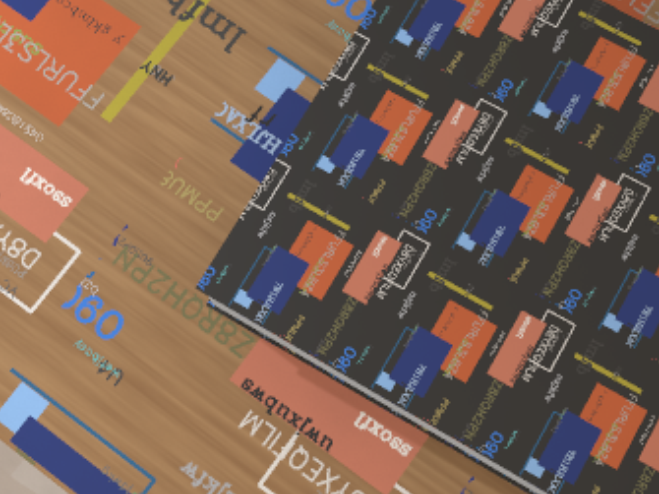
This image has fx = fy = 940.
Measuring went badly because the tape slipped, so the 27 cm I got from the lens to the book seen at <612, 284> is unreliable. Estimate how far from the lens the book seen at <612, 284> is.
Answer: approximately 31.4 cm
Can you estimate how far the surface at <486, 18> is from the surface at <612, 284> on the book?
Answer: approximately 10.3 cm
